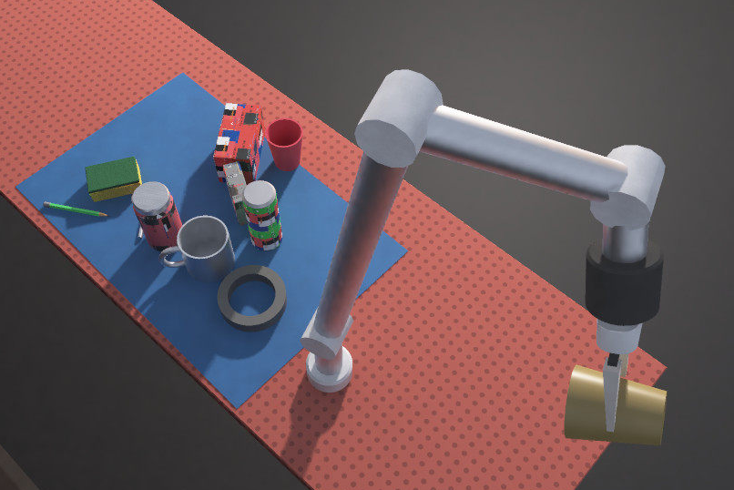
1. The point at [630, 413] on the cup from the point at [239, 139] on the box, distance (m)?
about 0.785 metres
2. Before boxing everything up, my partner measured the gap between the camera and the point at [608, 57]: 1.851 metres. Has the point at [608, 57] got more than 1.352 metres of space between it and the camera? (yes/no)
yes
